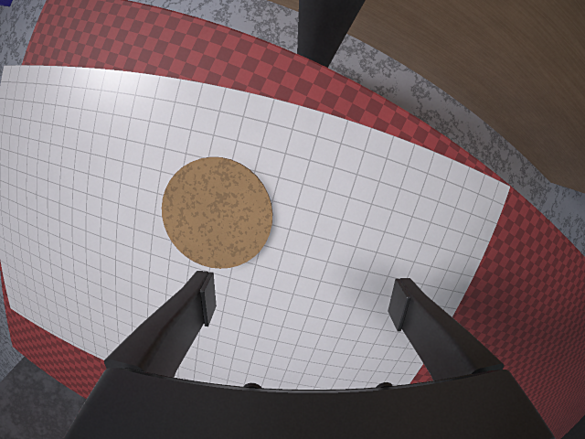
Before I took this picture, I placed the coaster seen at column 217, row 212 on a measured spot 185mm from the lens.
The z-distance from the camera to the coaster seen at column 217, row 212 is 185mm.
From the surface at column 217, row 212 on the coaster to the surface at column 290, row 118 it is 75mm.
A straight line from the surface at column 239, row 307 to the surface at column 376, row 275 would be 102mm long.
